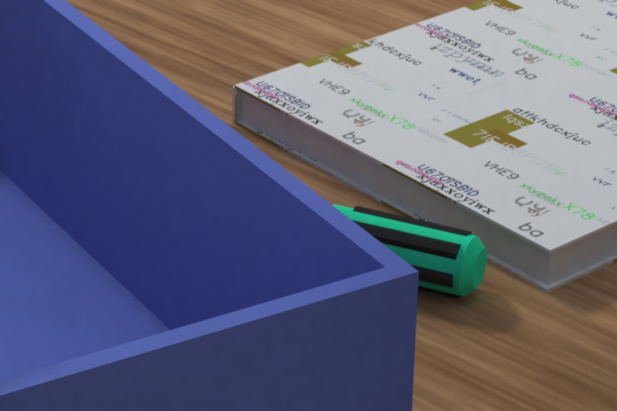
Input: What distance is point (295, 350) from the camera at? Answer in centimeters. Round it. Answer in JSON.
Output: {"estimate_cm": 51}
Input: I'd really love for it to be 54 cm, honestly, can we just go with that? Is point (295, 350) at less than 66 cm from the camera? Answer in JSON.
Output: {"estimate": true}
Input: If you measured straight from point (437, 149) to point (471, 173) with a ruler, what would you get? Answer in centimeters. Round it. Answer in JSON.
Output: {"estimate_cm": 2}
